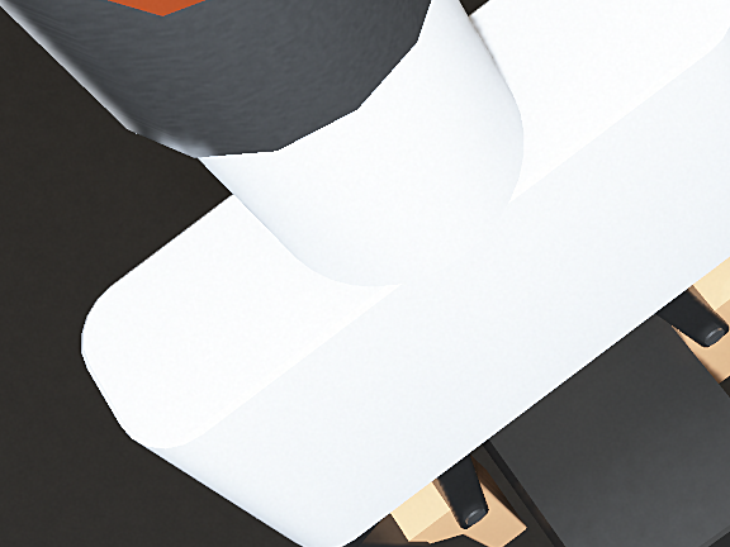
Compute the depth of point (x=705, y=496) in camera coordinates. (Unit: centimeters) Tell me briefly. Point (x=705, y=496) is at a depth of 32.2 cm.
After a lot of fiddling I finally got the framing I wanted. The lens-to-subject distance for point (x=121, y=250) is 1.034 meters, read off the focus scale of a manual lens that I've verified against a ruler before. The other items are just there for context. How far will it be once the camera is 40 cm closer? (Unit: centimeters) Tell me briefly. Going by the figure you gave, it's 63.4 cm.
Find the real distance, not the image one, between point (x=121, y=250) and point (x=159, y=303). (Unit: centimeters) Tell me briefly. The direct distance between point (x=121, y=250) and point (x=159, y=303) works out to 77.8 cm.
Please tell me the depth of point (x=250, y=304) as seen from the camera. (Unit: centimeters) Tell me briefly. Seen from the camera, point (x=250, y=304) lies at a depth of 25.9 cm.
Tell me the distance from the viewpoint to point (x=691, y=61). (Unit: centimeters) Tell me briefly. Measured from the camera, point (x=691, y=61) is 24.9 cm away.
